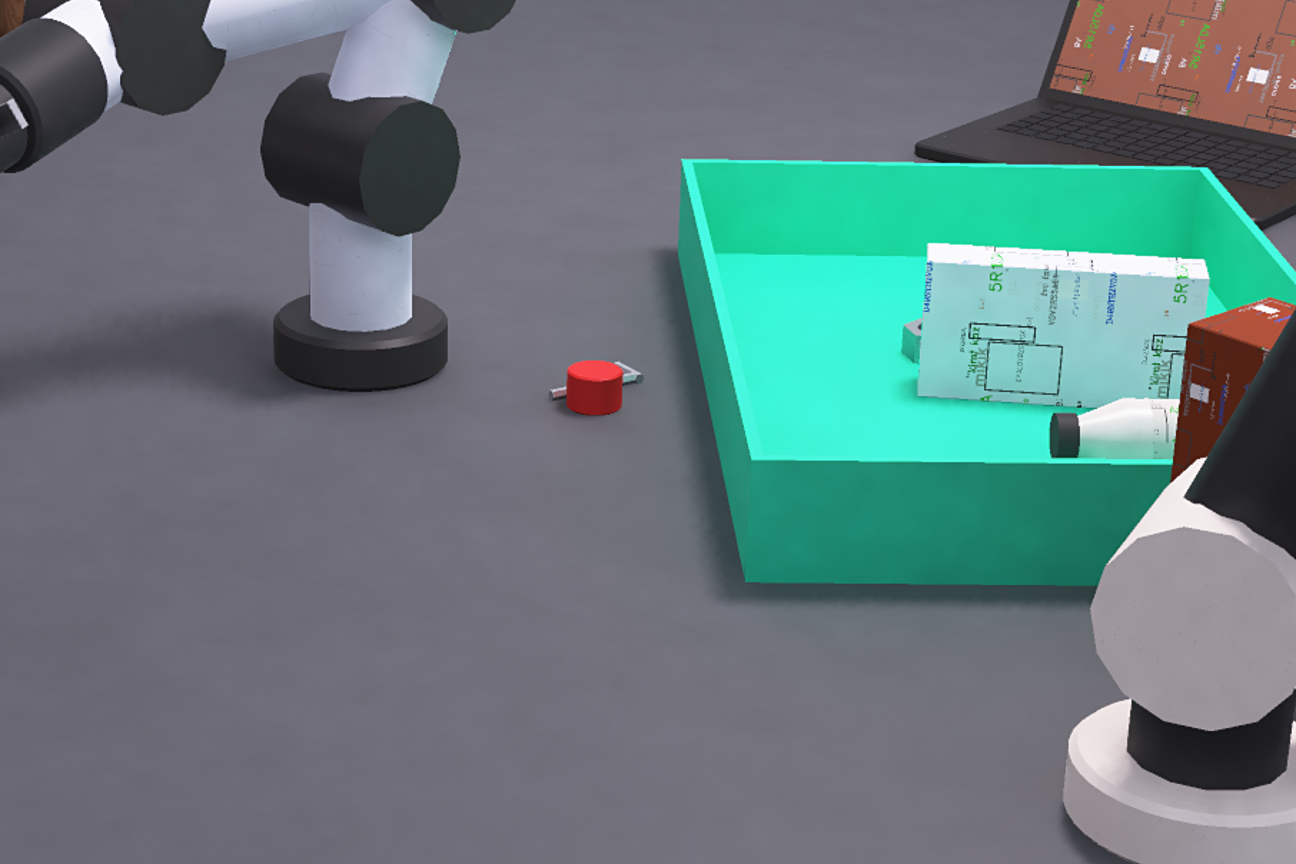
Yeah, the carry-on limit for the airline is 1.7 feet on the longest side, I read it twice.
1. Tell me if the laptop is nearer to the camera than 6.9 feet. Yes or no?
no
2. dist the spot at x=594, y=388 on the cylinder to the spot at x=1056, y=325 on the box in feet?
1 foot
